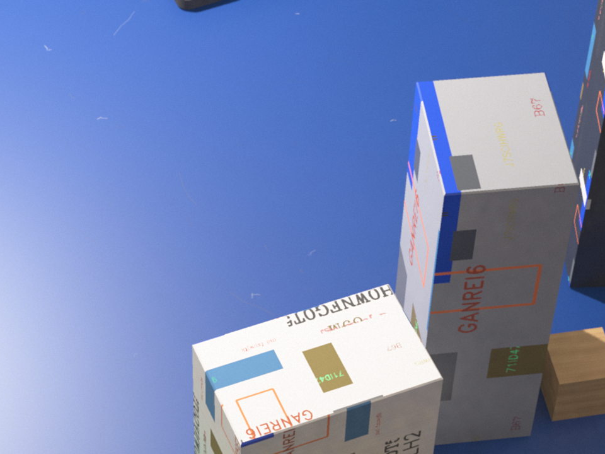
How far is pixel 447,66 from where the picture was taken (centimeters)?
approx. 132.2 centimetres
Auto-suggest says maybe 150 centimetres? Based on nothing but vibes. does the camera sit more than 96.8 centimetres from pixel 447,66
yes
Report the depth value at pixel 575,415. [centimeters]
approx. 113.3 centimetres
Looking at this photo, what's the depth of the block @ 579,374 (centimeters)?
approx. 111.1 centimetres
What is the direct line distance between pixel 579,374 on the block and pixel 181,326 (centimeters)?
approx. 23.5 centimetres
